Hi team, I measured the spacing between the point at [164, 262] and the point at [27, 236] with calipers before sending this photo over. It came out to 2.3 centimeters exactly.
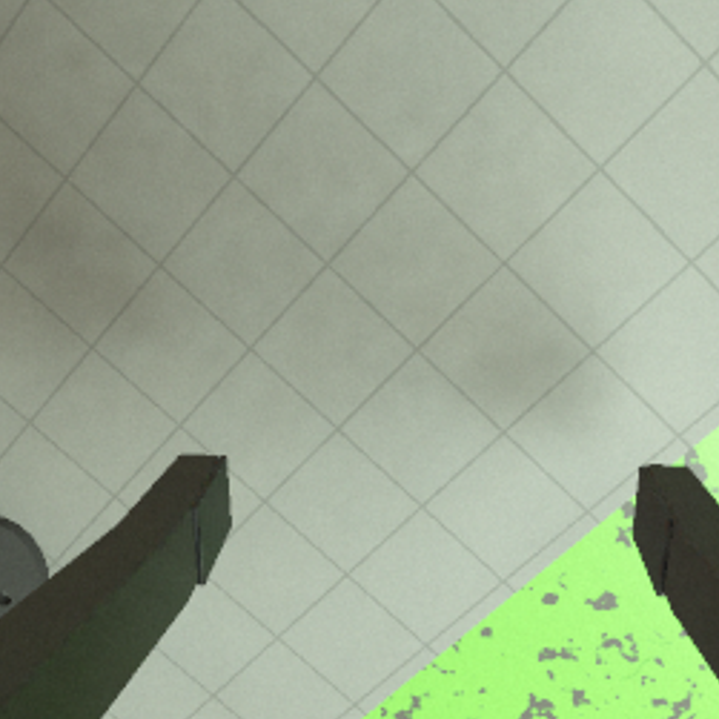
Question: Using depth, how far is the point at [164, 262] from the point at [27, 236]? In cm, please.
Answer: 2.3 cm.

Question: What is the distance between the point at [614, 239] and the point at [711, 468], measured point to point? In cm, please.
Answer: ~4 cm.

